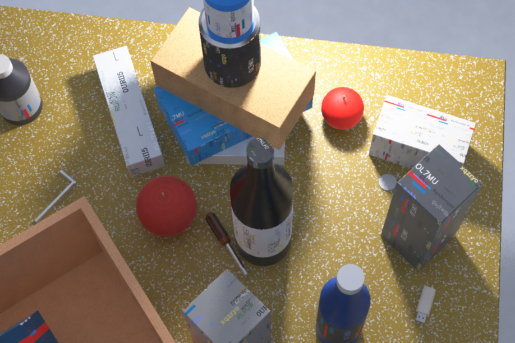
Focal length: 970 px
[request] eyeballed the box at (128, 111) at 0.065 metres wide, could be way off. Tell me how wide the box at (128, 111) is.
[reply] 0.049 metres.
